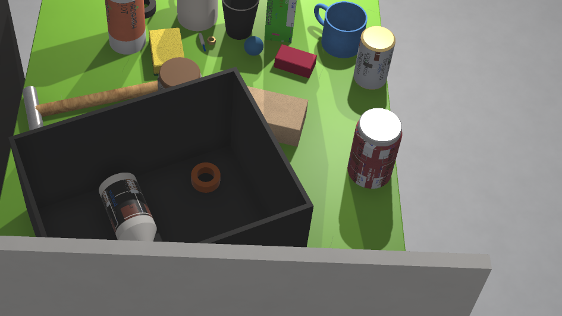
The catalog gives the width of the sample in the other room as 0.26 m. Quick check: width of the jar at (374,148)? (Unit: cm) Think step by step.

Depth ~ 166.9 cm
Edge pixels: (352, 143), (397, 153)
Size in the image = sqrt((397 - 352)**2 + (153 - 143)**2) = 46 px
Focal length ~ 960 px
Actual size = depth * size in the image / focal length = 166.9 * 46 / 960 = 8.0 cm
